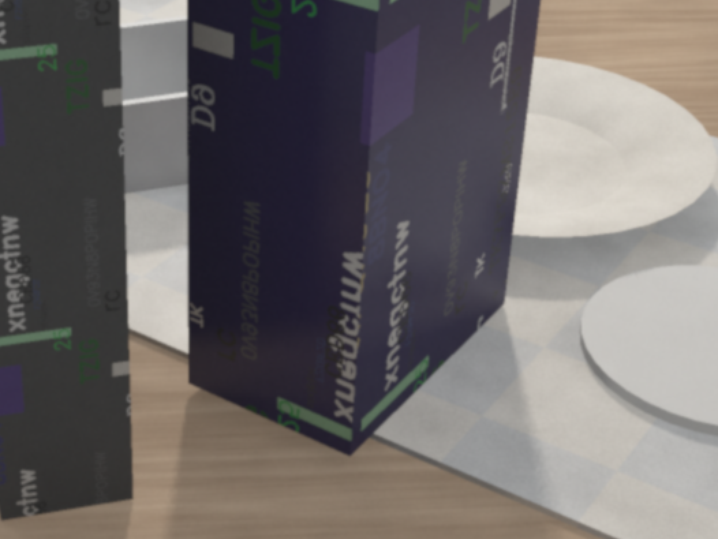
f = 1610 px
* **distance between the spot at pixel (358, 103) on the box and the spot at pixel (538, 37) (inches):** 13
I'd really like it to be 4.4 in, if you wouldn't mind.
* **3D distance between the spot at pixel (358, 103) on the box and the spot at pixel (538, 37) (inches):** 13
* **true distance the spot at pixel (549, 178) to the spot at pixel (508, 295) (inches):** 3
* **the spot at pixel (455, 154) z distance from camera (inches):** 18.3
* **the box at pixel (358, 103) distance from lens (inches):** 16.2
